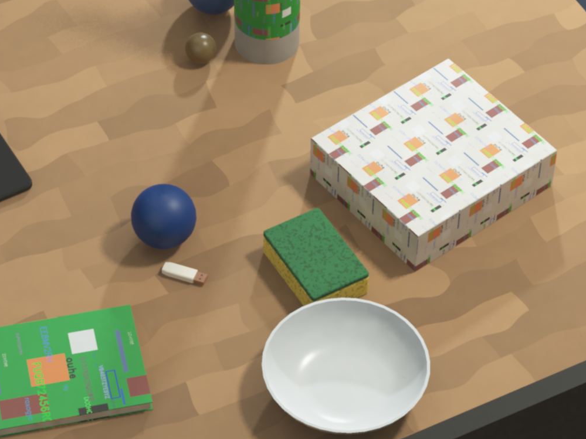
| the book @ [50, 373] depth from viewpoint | 2.17 m |
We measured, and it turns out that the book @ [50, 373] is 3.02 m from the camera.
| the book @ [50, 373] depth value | 3.02 m |
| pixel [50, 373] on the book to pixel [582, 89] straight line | 1 m |
